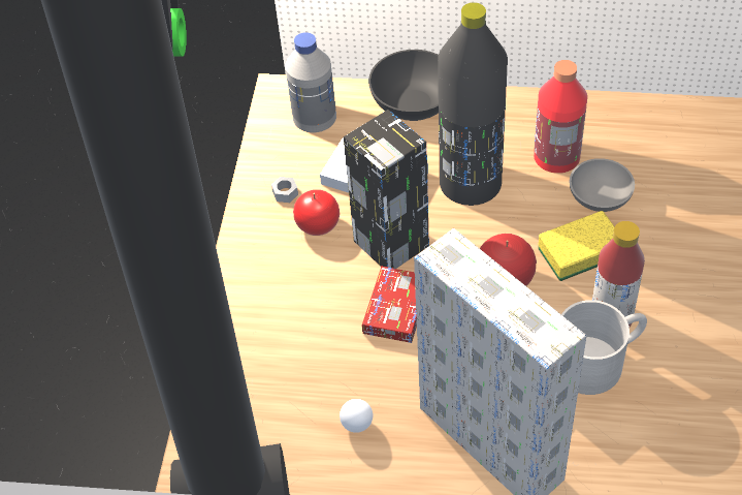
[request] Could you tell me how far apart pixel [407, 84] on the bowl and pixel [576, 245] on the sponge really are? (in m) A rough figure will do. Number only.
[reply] 0.4
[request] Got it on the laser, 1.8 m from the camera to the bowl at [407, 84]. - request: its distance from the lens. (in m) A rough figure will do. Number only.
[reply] 1.8
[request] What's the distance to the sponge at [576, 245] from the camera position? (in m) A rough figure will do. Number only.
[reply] 1.6
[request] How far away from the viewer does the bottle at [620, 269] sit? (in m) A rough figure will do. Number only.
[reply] 1.4
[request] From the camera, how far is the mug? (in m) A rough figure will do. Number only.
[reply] 1.5
